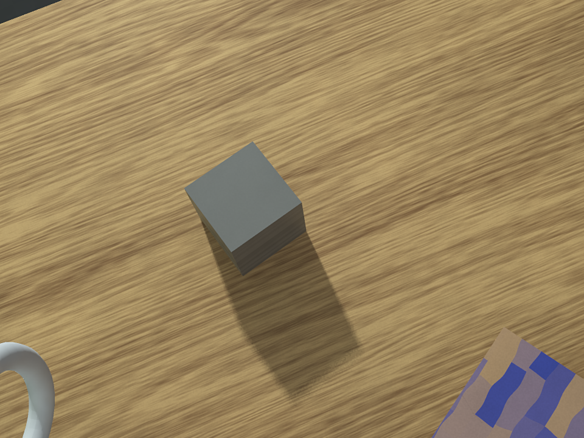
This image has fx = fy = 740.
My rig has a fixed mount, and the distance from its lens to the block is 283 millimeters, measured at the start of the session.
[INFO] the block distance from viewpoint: 283 millimeters
